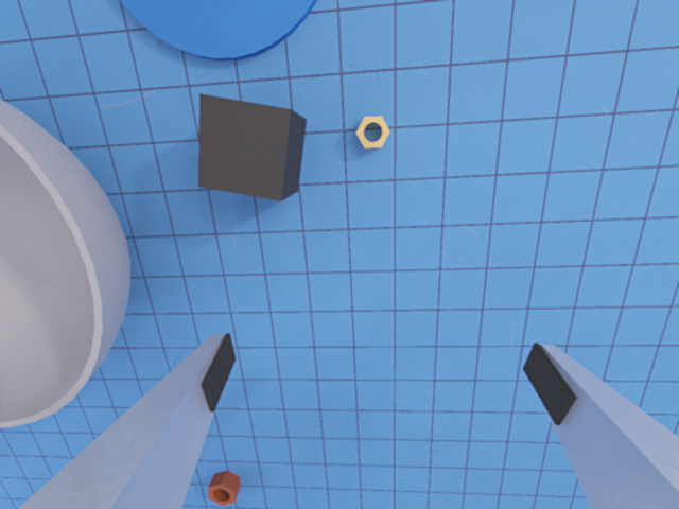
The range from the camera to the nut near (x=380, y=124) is 13.4 cm.
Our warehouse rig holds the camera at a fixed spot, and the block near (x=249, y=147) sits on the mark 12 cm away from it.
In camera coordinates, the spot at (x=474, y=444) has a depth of 20.4 cm.
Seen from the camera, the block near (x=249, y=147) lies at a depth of 12 cm.
